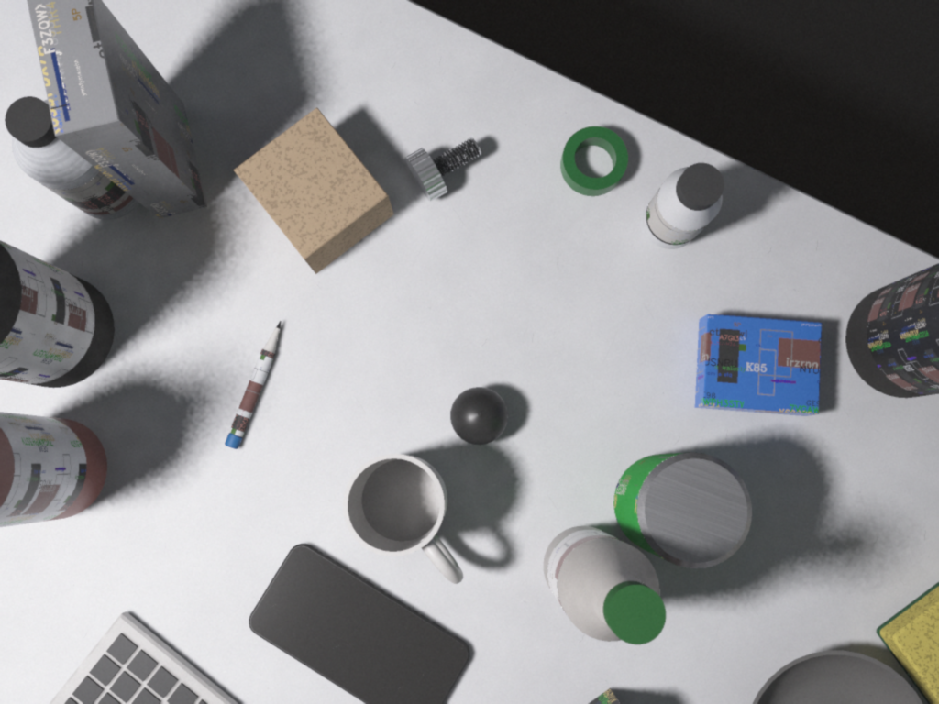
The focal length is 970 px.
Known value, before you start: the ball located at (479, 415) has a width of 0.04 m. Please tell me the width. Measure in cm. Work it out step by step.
Actual size ≈ 4.0 cm (given)
No estimate is needed, so the answer is 4.0 cm.
